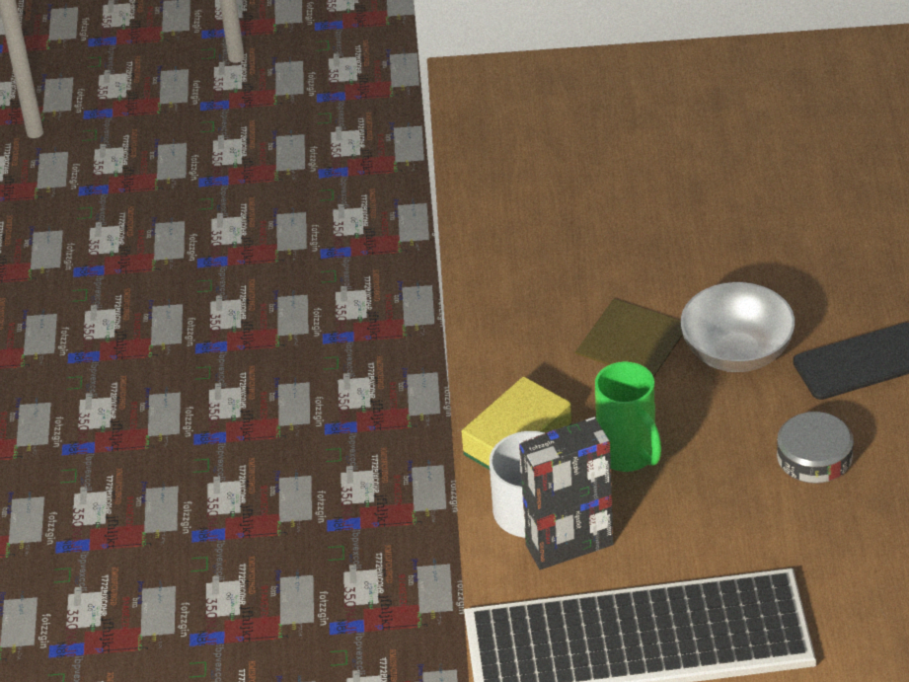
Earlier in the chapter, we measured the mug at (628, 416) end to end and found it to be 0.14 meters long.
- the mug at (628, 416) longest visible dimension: 0.14 meters.
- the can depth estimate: 3.68 meters.
